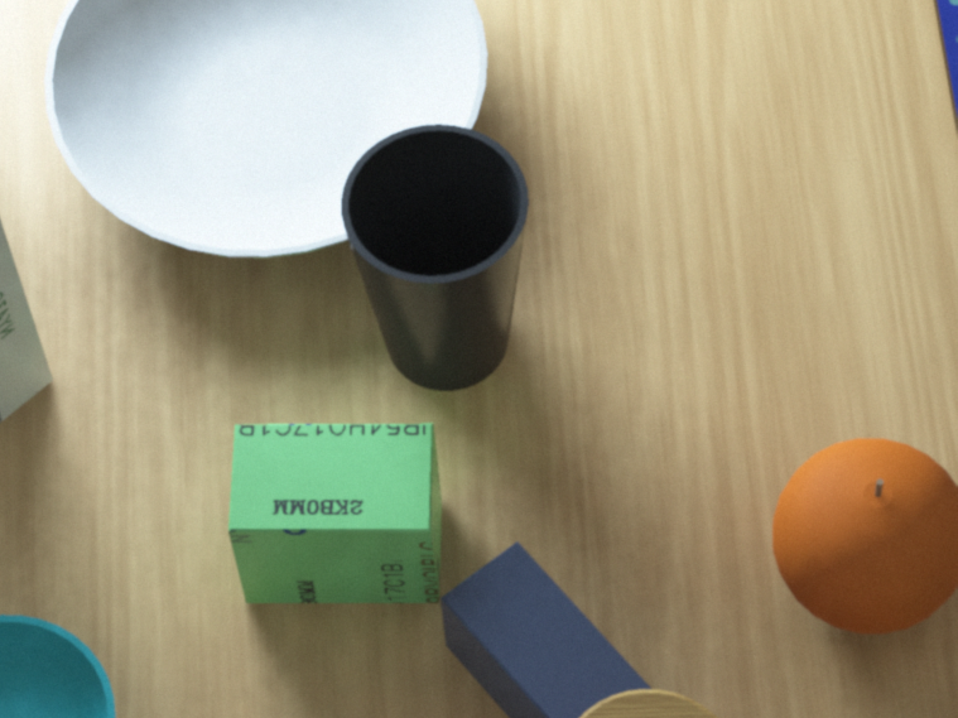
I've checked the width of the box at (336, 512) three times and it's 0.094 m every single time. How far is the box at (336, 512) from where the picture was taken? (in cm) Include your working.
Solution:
Physical size ≈ 9.4 cm (as stated)
Edge pixels: (230, 513), (441, 513)
Size in the image = 441 - 230 = 211 px
Focal length ≈ 3070 px
Depth = focal length · physical size / size in the image = 3070 · 9.4 / 211 = 136.8 cm
